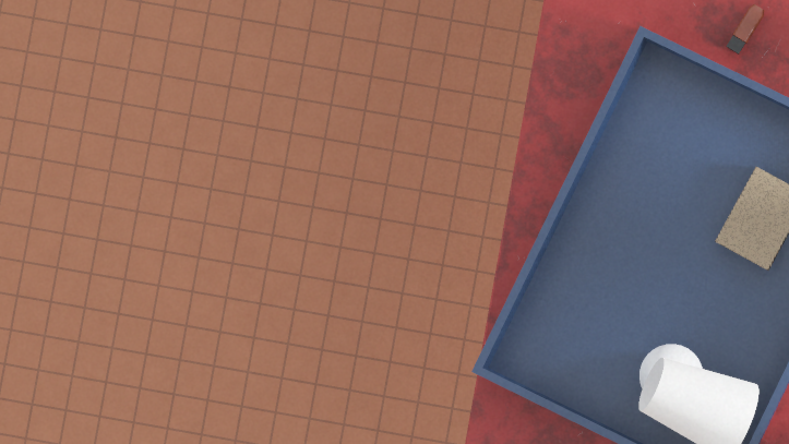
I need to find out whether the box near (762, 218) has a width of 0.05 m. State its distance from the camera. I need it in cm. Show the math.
Real size ≈ 6.2 cm
Endpoints: (736, 204), (788, 232)
Size in pixels = √((788 − 736)² + (232 − 204)²) = 59 px
Focal length ≈ 4610 px
Depth = focal length × real size ÷ size in pixels = 4610 × 6.2 ÷ 59 = 484.4 cm
